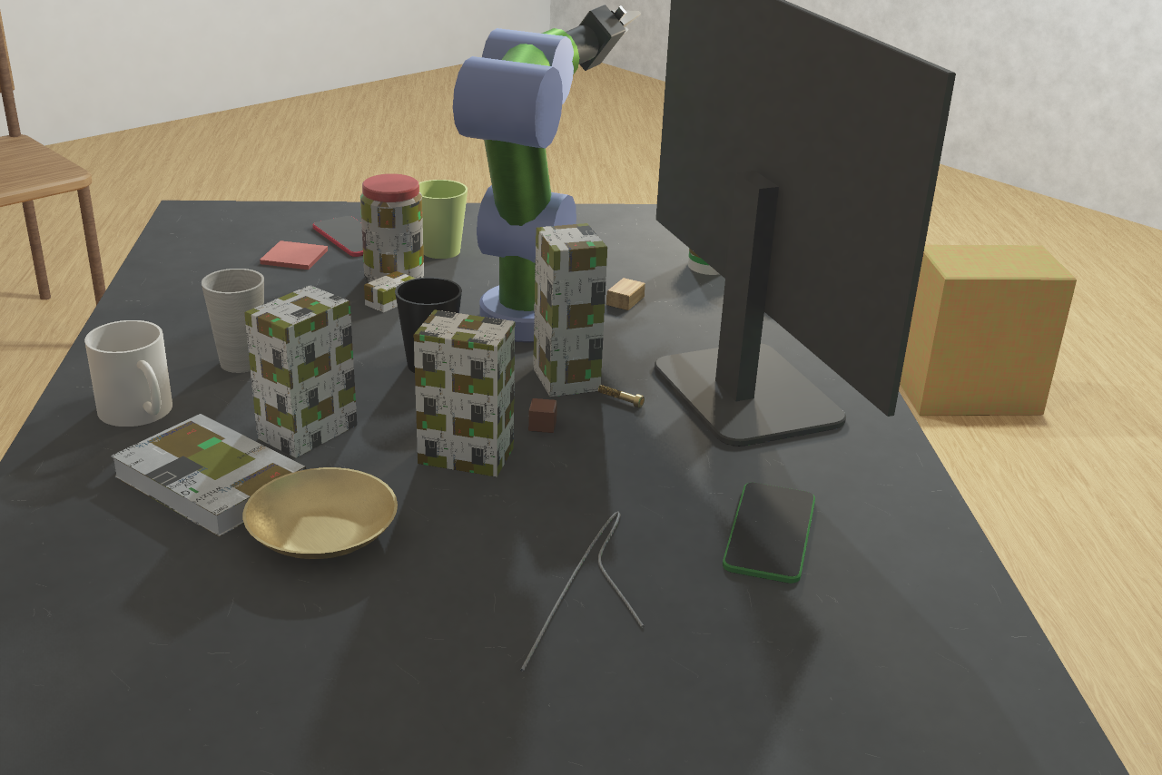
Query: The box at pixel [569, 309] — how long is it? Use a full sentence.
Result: The span of the box at pixel [569, 309] along its longest direction is 0.7 ft.
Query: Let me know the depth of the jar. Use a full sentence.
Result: Along the camera's viewing axis, the jar is 5.7 ft out.
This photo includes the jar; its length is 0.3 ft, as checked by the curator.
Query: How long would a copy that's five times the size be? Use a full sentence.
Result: It works out to 1.5 ft.
